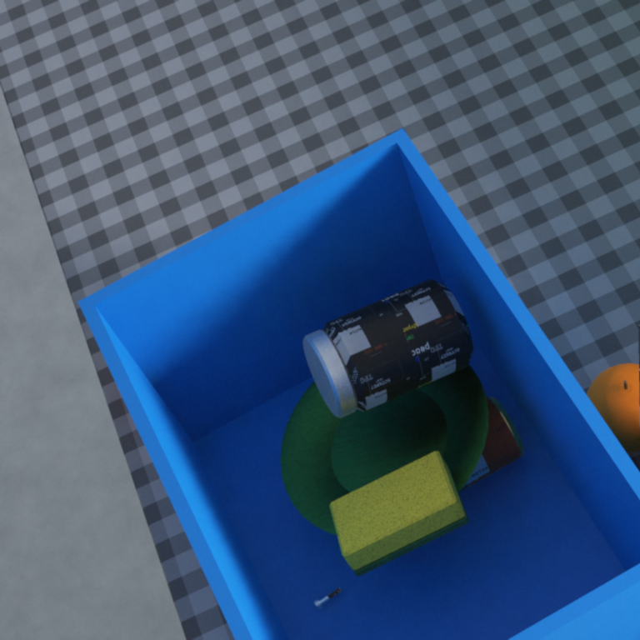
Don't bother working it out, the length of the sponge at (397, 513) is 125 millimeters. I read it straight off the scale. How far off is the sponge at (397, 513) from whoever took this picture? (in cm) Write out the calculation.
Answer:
Actual size = 12.5 cm (as stated)
Edge pixels: (339, 542), (455, 485)
Size in the image = sqrt((455 - 339)^2 + (542 - 485)^2) = 129 px
Focal length ≈ 1500 px
Depth = focal length * actual size / size in the image = 1500 * 12.5 / 129 = 145.3 cm
